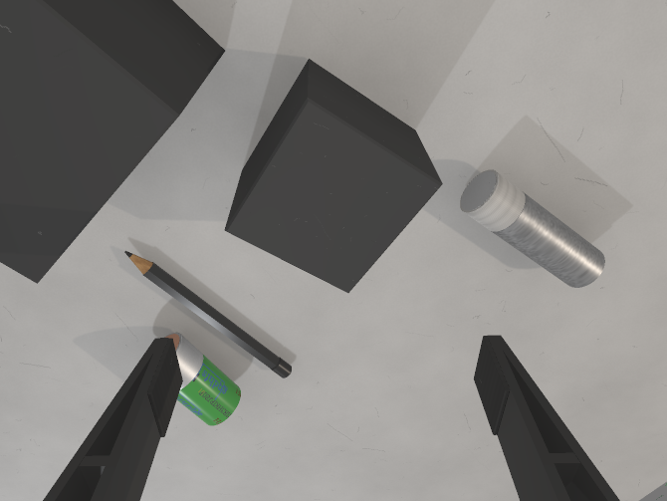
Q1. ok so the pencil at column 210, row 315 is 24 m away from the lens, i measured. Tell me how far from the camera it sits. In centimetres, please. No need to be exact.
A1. I think there's been a mix-up: it looks like 24 cm, not 24 m.

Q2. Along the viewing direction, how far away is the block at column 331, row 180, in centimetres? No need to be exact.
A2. 15 cm

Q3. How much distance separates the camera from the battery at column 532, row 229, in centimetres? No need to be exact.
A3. 20 cm

